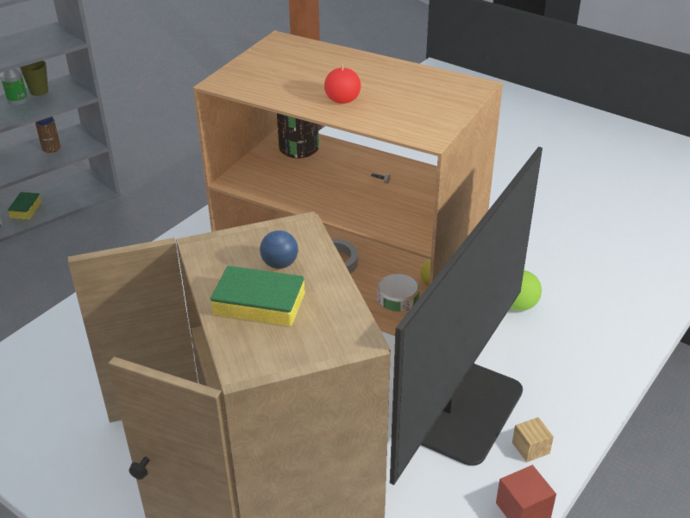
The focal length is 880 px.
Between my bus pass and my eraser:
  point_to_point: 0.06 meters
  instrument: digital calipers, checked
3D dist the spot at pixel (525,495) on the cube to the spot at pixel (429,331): 0.32 meters
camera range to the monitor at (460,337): 1.41 meters
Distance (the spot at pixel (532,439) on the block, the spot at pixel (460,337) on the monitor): 0.22 meters
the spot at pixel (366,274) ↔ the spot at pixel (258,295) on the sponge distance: 0.67 meters
